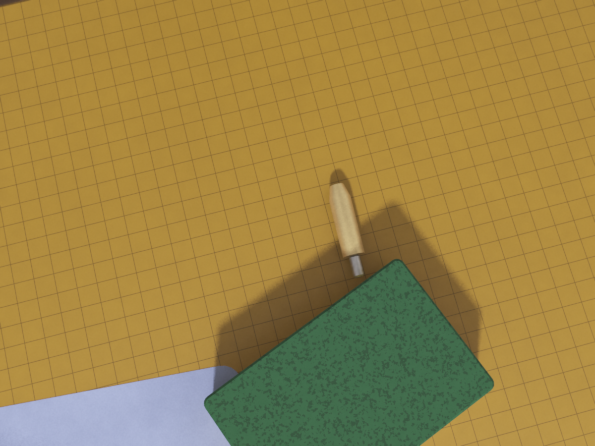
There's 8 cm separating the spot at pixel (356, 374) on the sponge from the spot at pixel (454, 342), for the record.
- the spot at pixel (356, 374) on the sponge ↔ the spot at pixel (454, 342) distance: 8 cm
